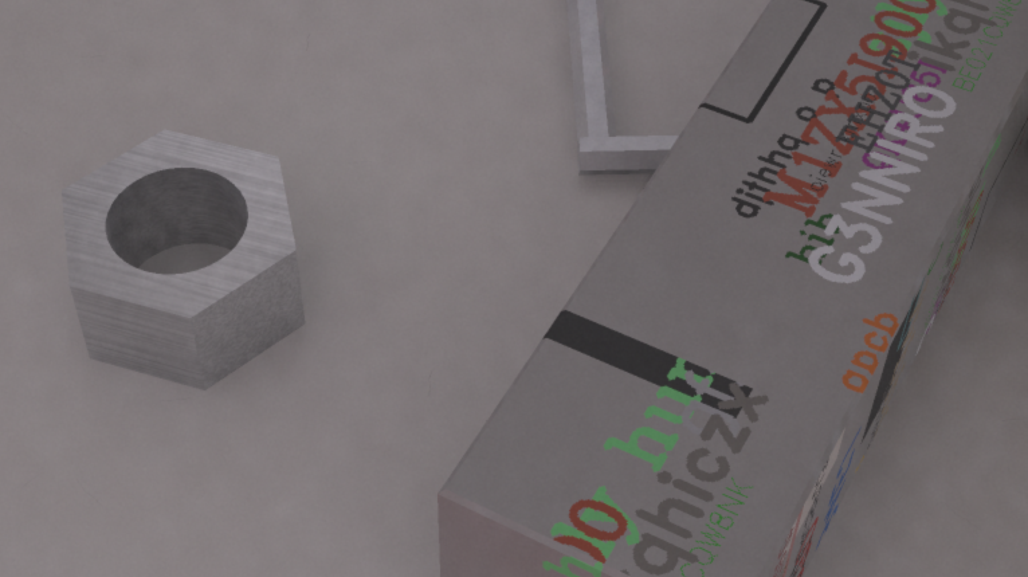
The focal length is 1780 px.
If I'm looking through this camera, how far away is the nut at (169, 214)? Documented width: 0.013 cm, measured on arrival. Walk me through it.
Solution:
0.013 cm can't be right, so I'll go by the picture.
Real size ≈ 3.8 cm
Edge pixels: (68, 280), (293, 239)
Apparent size = √((293 − 68)² + (280 − 239)²) = 229 px
Depth = focal length × real size / apparent size = 1780 × 3.8 / 229 = 29.5 cm
